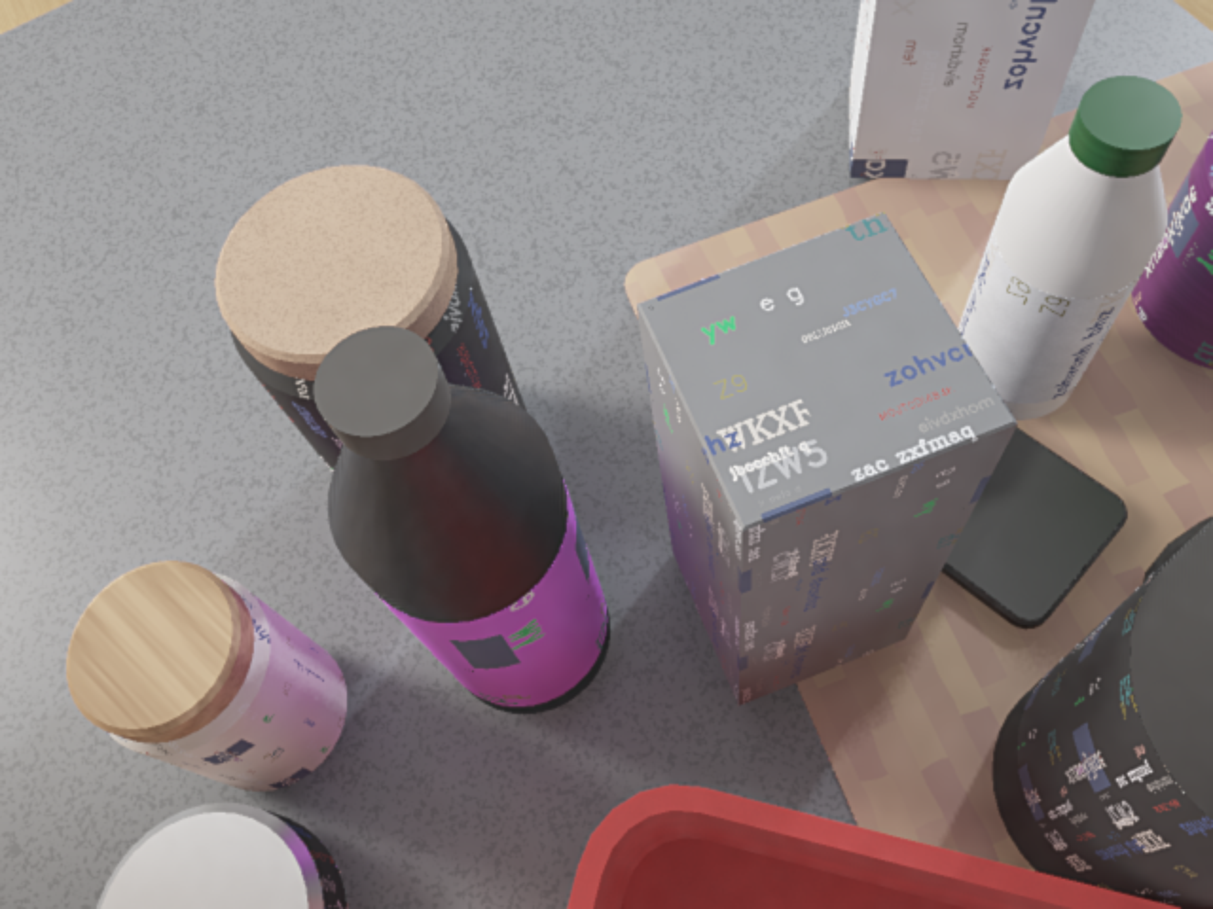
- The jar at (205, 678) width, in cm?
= 6.2
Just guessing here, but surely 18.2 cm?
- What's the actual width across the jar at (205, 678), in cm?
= 6.2
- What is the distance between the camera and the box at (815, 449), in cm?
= 25.7
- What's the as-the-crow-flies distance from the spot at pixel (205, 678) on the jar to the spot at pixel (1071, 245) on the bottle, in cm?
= 31.6
